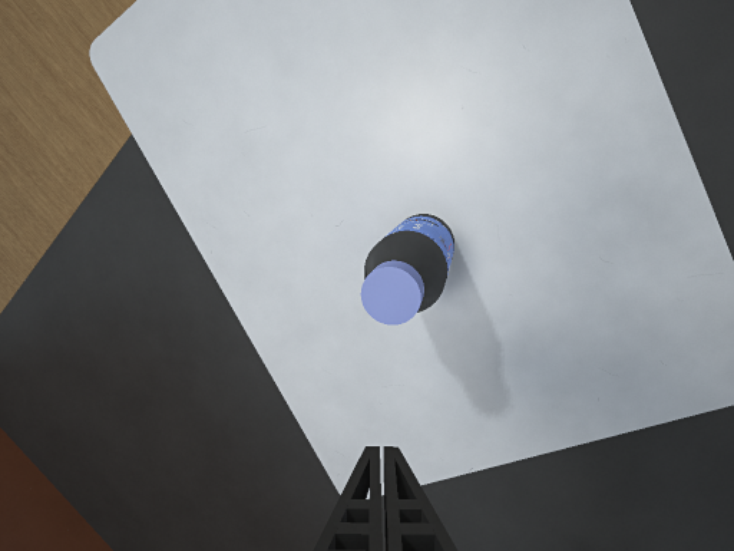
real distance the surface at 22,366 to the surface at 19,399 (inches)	1.9
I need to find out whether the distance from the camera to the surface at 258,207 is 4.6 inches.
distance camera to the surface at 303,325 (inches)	14.7
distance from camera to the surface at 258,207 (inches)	13.9
